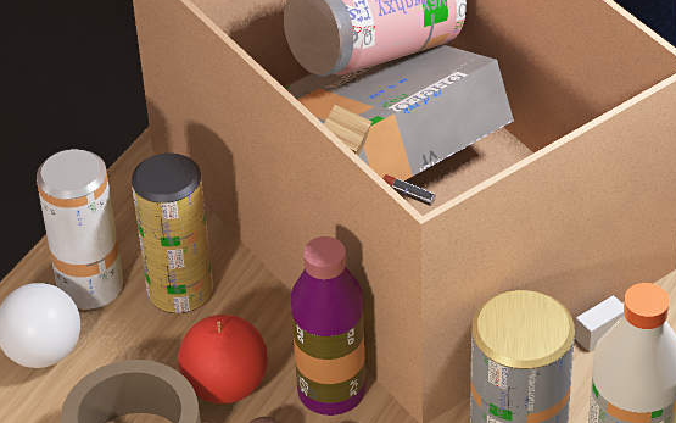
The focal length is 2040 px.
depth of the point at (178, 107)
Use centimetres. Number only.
167

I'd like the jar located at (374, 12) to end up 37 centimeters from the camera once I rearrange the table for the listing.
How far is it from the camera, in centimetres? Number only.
162

